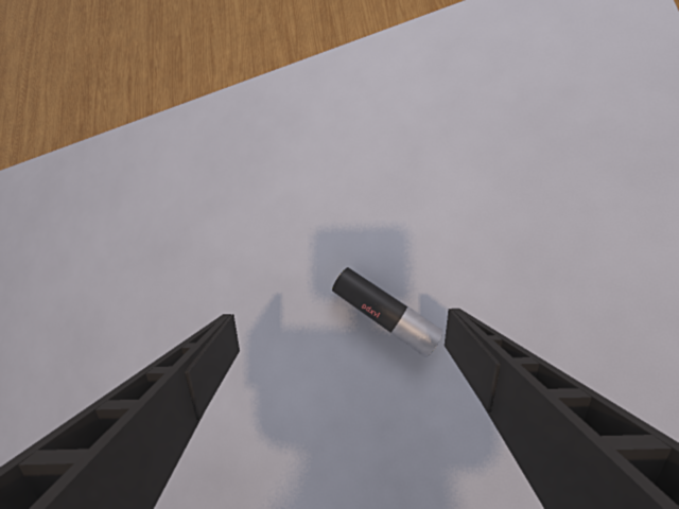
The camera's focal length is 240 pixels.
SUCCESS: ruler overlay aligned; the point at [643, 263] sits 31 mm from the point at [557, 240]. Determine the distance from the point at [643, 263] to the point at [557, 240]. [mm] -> 31
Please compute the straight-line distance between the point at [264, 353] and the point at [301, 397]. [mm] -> 30
